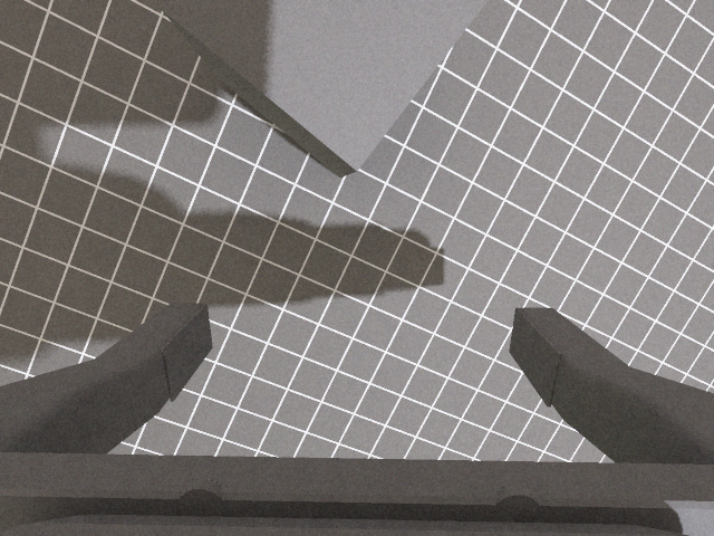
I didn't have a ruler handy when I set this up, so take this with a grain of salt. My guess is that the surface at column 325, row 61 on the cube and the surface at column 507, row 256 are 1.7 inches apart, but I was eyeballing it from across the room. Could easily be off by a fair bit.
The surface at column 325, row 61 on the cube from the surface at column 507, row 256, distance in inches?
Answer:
4 inches
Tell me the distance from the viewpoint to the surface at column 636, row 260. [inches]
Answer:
6.1 inches
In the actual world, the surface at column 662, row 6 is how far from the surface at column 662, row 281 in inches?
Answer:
4.1 inches
